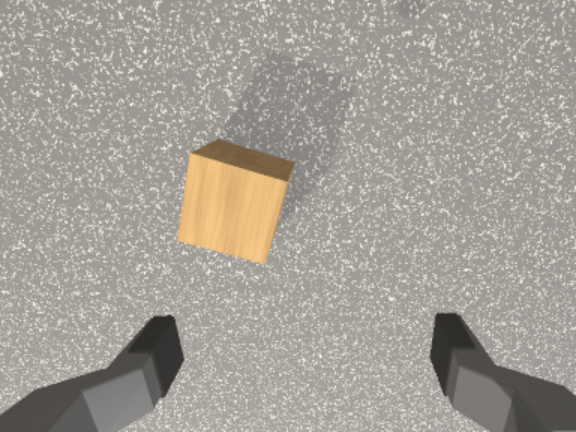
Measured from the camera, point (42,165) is 26.8 centimeters away.
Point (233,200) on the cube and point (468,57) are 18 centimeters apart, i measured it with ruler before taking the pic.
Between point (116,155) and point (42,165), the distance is 5.7 centimeters.
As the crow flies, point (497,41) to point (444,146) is 7.1 centimeters.
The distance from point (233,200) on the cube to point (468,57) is 18 centimeters.
